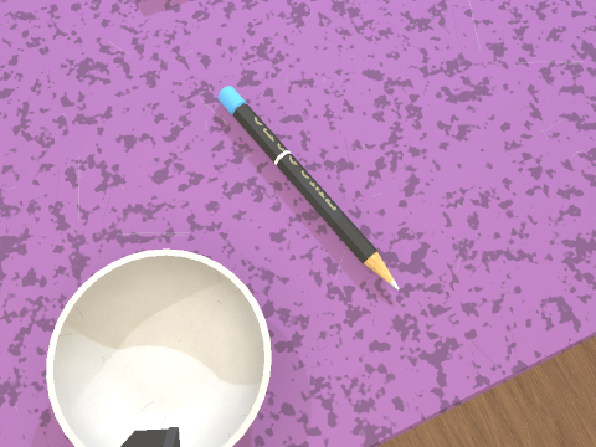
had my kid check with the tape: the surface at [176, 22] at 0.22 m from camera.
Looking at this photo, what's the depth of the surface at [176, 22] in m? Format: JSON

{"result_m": 0.22}

